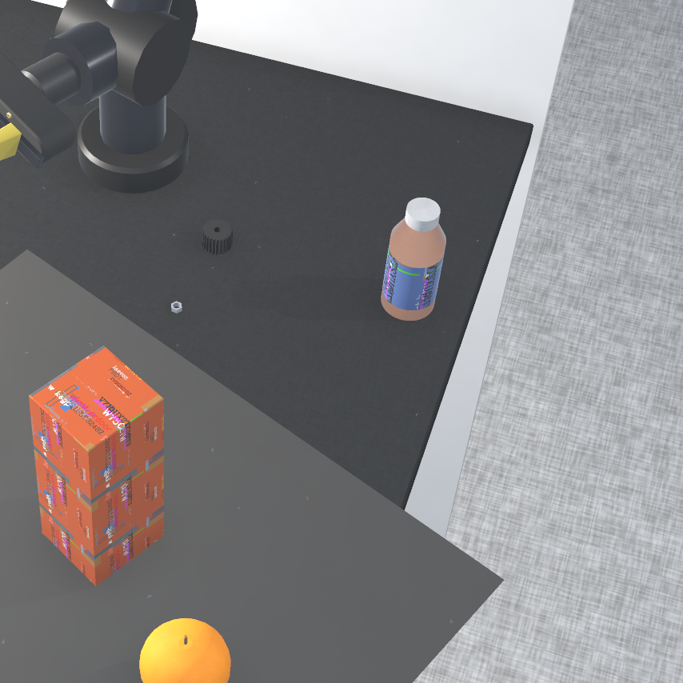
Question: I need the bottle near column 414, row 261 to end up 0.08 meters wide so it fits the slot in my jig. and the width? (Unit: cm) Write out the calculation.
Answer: Distance from the camera ≈ 149.9 cm
Endpoints: (388, 254), (441, 263)
Span in pixels = √((441 − 388)² + (263 − 254)²) = 54 px
Focal length ≈ 1650 px
Real span = distance from the camera × span in pixels ÷ focal length = 149.9 × 54 ÷ 1650 = 4.9 cm
